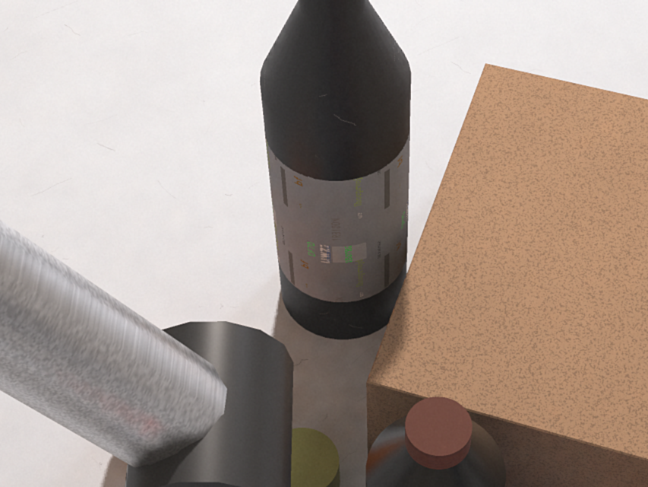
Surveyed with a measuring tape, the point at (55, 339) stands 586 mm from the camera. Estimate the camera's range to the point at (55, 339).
586 mm.

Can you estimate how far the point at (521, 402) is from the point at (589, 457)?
~51 mm.

